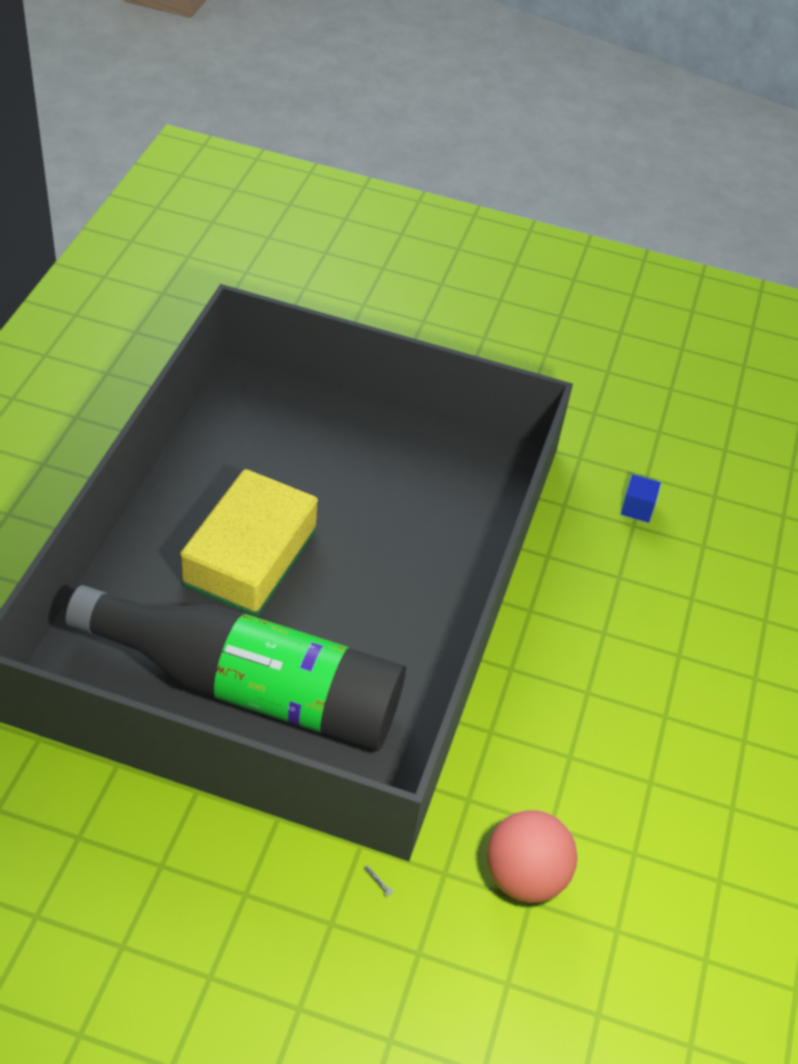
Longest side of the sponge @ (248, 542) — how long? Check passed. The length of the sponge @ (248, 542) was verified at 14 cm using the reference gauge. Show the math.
True size = 14.0 cm (your figure)
There's nothing to calculate: the length is 14.0 cm.
